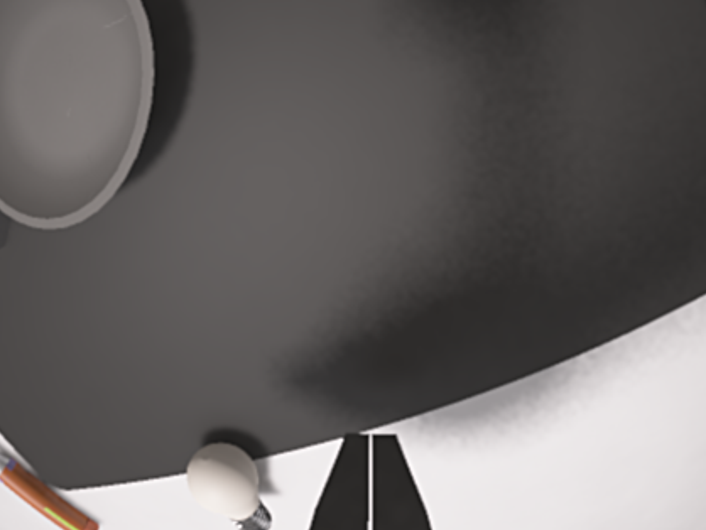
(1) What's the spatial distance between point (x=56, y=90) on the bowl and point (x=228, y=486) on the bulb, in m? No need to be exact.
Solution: About 0.14 m
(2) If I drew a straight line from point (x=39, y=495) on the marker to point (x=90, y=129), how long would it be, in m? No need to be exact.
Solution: About 0.23 m
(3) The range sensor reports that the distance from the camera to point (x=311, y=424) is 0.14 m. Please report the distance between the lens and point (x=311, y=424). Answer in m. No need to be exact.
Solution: 0.14 m
